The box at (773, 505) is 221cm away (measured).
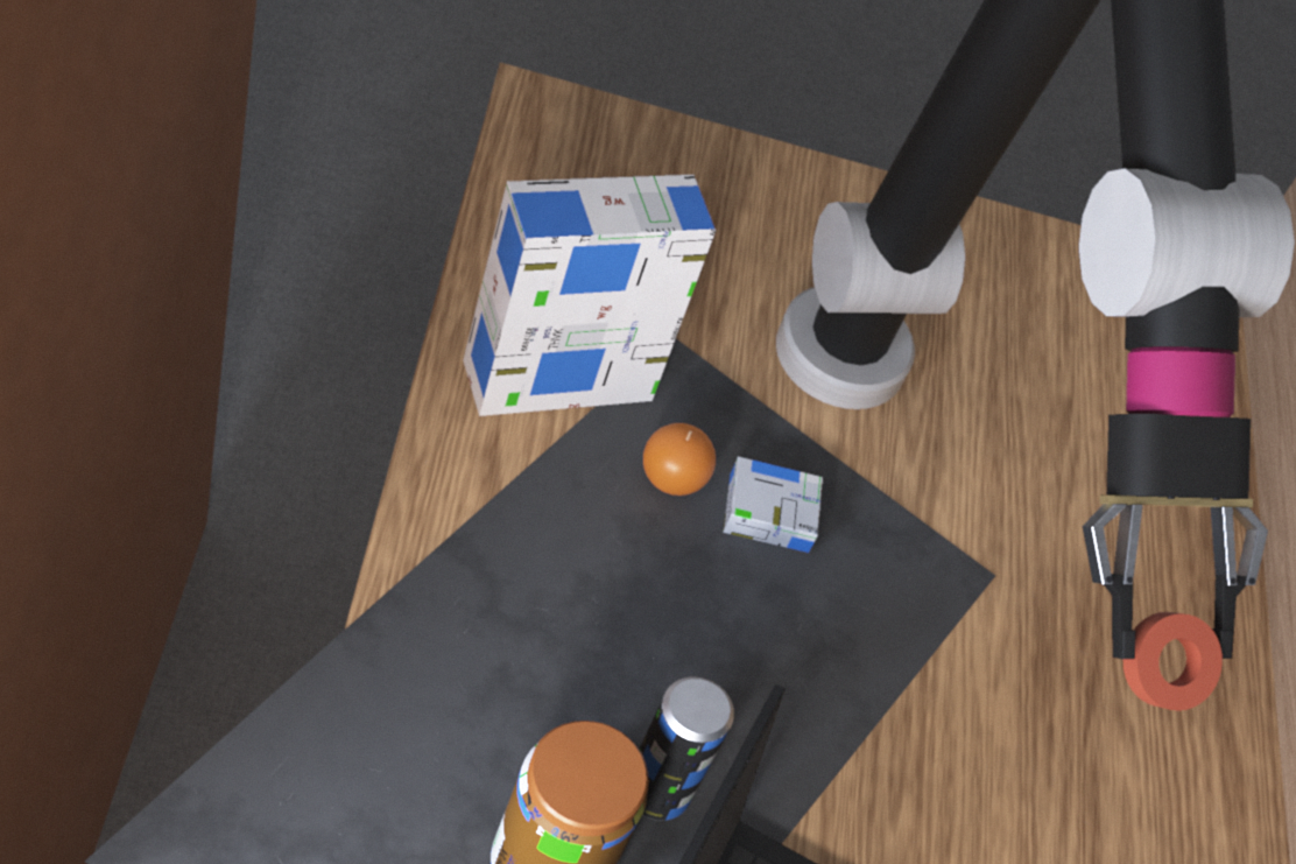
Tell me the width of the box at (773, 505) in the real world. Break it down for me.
Depth = 221.0 cm, as given
Endpoints: (729, 494), (819, 515)
Size in the image = √((819 - 729)² + (515 - 494)²) = 92 px
Focal length ≈ 1940 px
Physical size = depth × size in the image / focal length = 221.0 × 92 / 1940 = 10.5 cm
